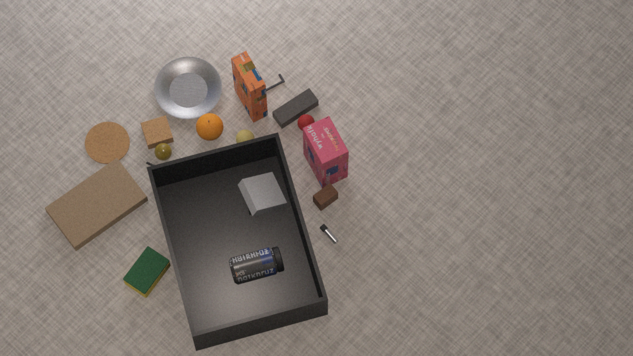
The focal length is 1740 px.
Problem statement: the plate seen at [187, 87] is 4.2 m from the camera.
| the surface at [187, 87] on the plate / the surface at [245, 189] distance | 0.33 m. |
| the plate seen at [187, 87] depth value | 4.2 m. |
